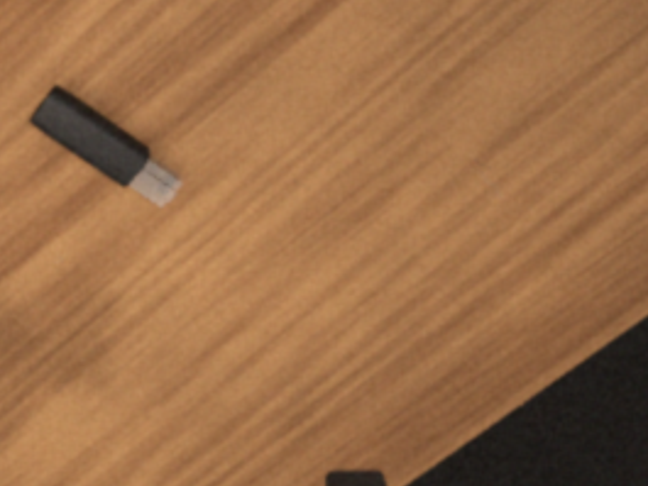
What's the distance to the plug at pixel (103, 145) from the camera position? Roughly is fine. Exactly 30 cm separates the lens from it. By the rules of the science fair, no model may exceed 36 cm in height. 30 cm
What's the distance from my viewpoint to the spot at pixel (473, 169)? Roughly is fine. 35 cm
